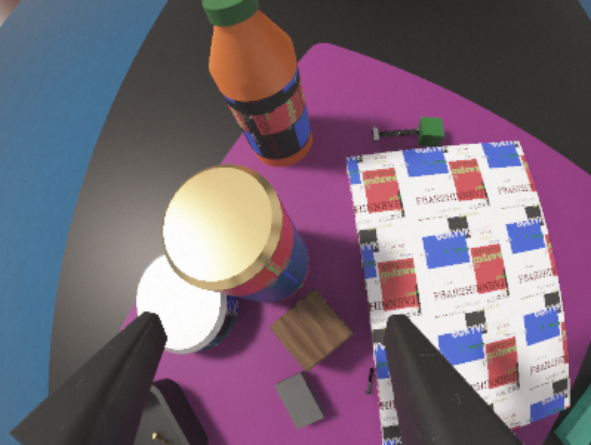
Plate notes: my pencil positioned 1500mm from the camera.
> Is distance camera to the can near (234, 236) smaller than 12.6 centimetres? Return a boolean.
False
